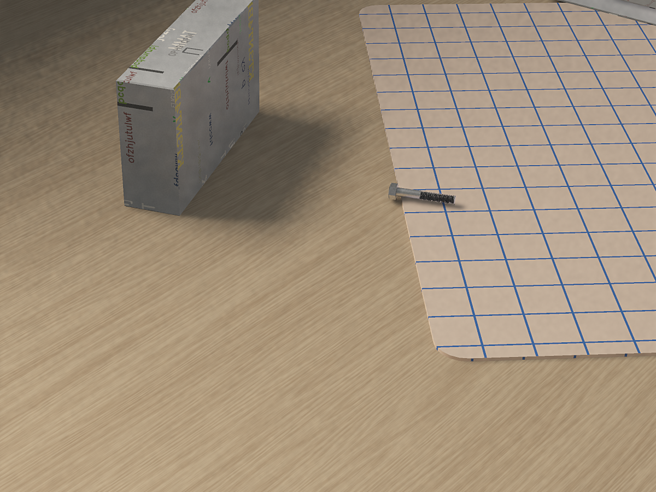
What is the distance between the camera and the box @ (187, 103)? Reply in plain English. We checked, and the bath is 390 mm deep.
I'd estimate 893 mm.
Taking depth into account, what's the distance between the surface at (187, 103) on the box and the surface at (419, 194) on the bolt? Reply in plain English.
approx 161 mm
